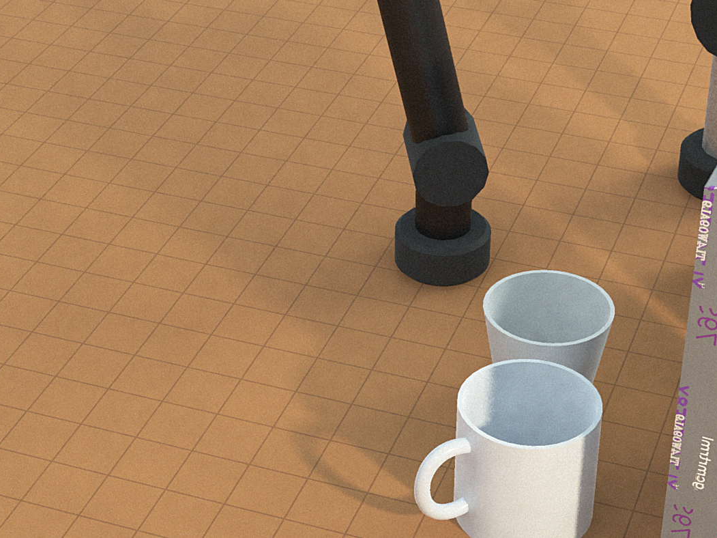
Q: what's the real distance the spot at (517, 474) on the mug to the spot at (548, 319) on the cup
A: It comes to 20 cm.
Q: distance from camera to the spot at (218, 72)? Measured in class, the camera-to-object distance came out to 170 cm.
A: That's 170 cm.
